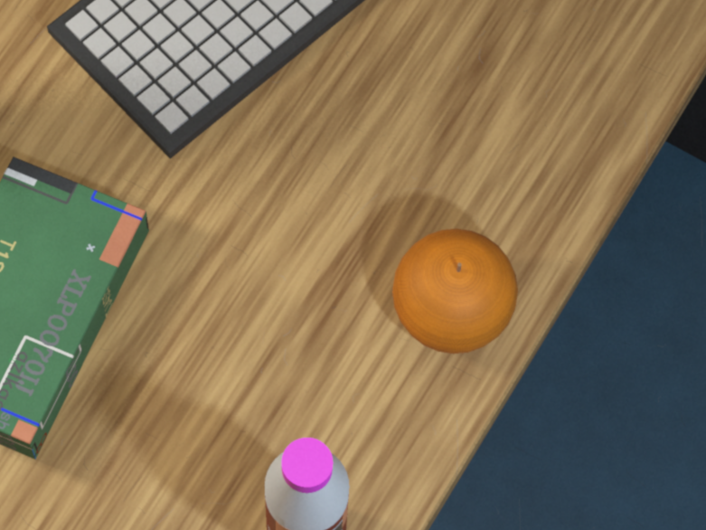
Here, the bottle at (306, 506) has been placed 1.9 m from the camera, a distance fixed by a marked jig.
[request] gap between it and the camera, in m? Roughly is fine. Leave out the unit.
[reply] 1.9
